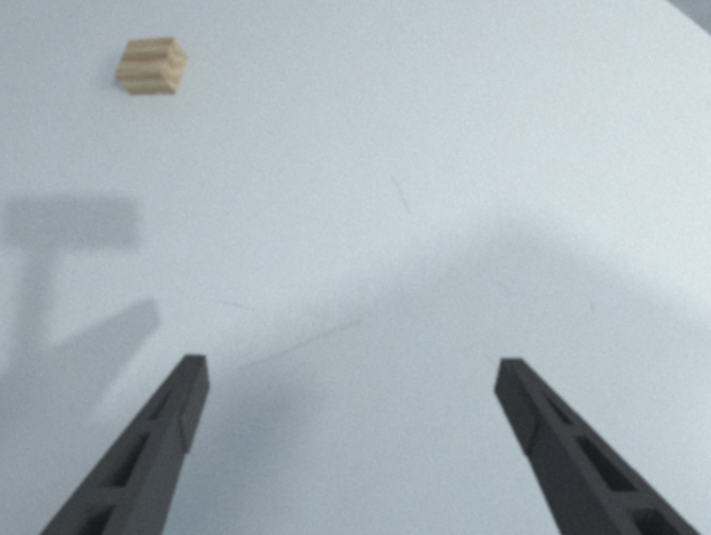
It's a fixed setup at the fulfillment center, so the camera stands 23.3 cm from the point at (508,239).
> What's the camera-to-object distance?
23.3 cm
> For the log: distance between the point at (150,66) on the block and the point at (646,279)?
31.6 cm
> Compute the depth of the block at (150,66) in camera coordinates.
29.2 cm
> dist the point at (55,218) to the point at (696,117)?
37.8 cm
